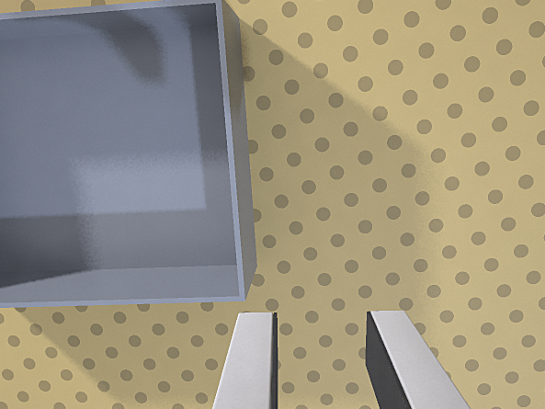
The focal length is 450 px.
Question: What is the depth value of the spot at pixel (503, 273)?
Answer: roughly 20.6 cm

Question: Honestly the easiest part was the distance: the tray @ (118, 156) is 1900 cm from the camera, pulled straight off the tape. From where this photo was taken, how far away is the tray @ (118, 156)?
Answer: 1900 cm can't be right. It looks like about 20.7 cm.

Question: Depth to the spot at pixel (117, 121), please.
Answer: roughly 20.4 cm

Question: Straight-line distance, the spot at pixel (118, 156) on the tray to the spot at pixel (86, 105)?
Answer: roughly 2.6 cm

